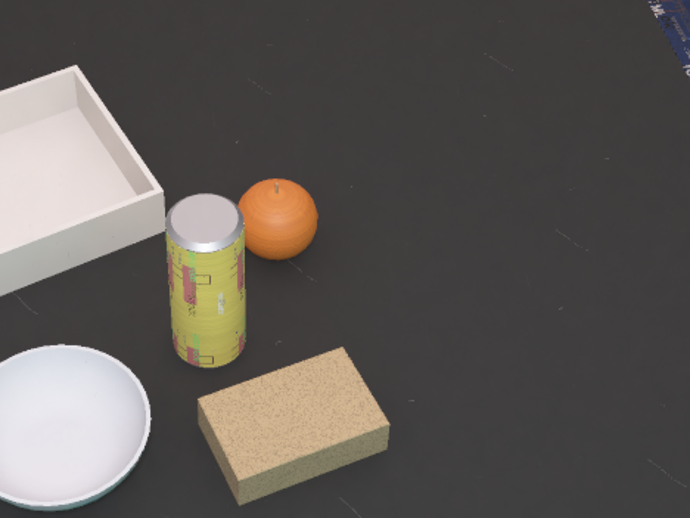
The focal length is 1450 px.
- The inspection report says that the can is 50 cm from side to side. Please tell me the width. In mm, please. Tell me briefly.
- About 50 mm, going by the photo. Is 50 cm a typo?
